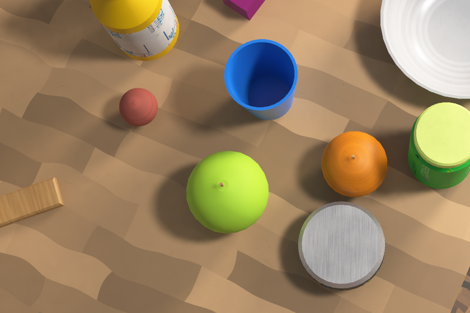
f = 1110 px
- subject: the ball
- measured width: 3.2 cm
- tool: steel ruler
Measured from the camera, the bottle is 88.1 cm away.
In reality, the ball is 3.2 cm wide.
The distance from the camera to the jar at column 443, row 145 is 84.2 cm.
